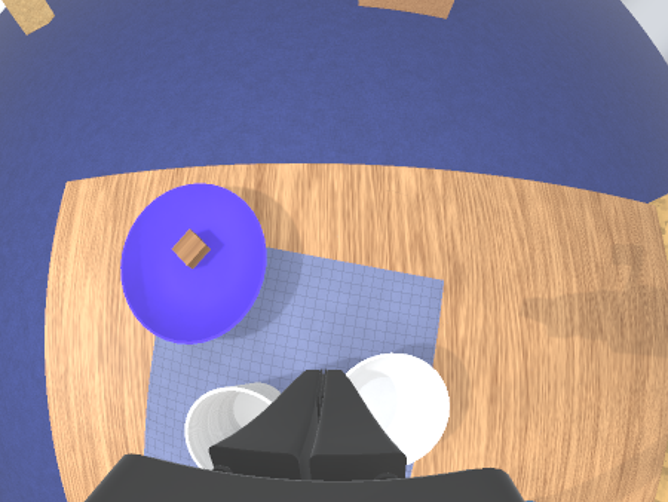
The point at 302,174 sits 37.1cm from the camera.
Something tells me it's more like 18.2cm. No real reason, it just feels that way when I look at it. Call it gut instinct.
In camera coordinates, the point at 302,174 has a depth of 37.1cm.
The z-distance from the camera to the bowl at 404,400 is 30.9cm.
